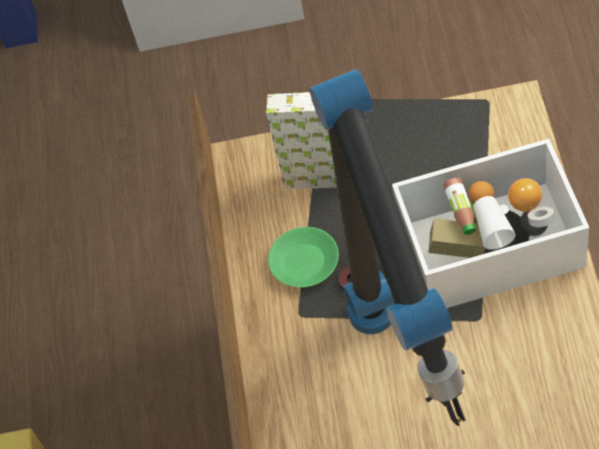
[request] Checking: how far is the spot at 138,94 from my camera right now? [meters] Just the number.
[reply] 5
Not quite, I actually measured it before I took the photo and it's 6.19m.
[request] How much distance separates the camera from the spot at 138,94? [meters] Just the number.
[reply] 6.19
